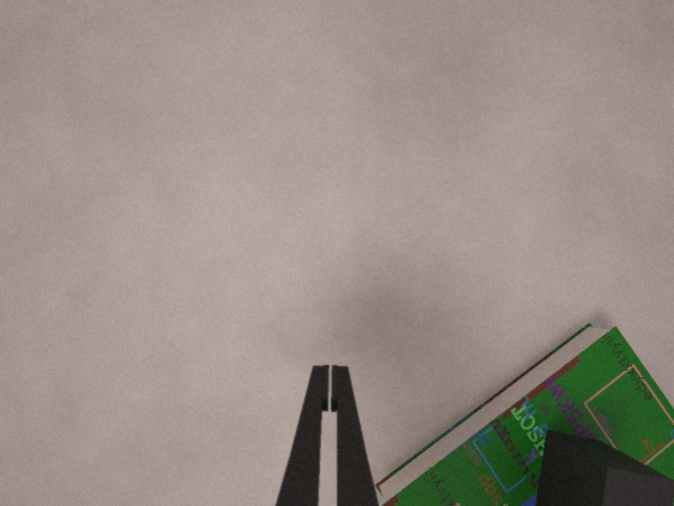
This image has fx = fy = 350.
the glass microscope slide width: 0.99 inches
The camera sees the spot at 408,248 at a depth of 8.9 inches.
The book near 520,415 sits 7.9 inches from the camera.
